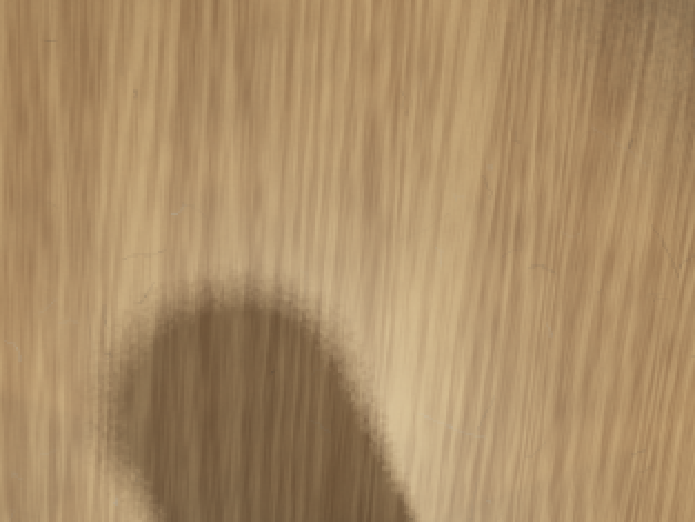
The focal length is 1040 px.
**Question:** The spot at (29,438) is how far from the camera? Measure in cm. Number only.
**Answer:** 23.7

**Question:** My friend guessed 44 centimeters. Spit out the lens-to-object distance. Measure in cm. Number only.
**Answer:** 23.7

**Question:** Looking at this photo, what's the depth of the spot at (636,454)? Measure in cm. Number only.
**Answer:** 28.3

